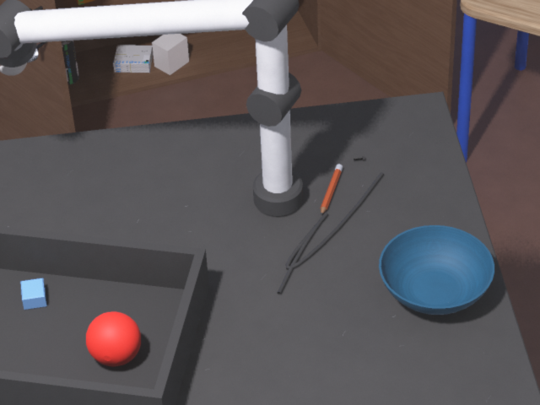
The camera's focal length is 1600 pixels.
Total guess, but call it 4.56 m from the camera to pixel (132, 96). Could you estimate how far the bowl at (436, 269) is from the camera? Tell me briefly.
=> Maybe 2.21 m.
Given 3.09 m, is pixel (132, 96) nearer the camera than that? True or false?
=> False
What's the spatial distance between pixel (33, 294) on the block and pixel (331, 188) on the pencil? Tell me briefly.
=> Estimated: 0.46 m.
